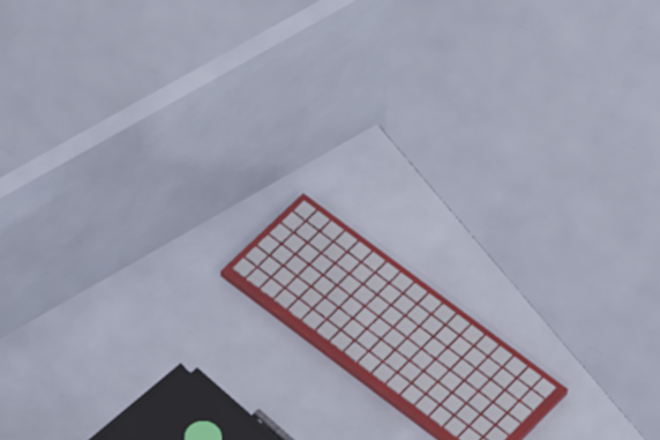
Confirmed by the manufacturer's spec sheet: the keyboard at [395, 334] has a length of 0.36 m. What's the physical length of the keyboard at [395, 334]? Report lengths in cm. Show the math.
Actual span ≈ 36.0 cm (given)
Answer: 36.0 cm
